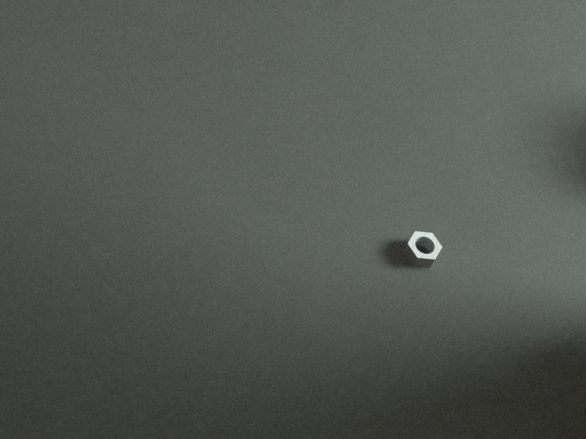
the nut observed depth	29.1 inches
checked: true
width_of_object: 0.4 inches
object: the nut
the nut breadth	0.4 inches
